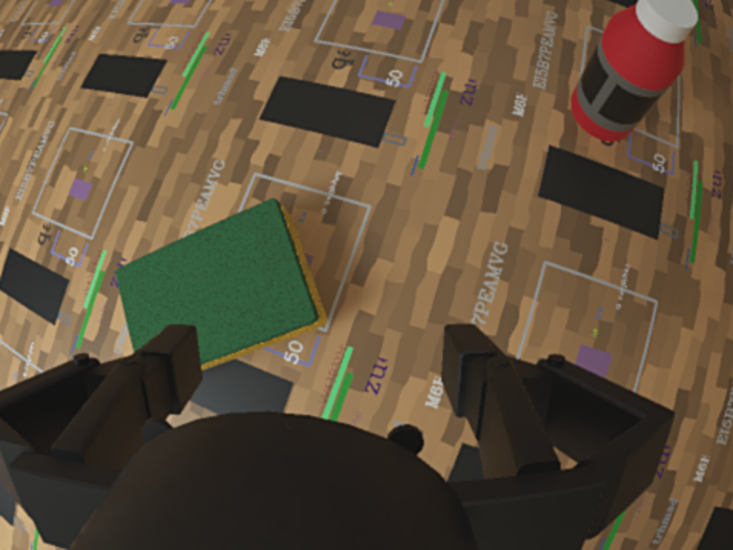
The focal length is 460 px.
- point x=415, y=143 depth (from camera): 27.4 centimetres
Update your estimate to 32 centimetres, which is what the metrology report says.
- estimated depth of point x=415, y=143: 32 centimetres
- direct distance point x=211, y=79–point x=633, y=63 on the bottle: 32.4 centimetres
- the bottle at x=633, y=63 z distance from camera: 21.8 centimetres
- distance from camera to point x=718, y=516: 24.5 centimetres
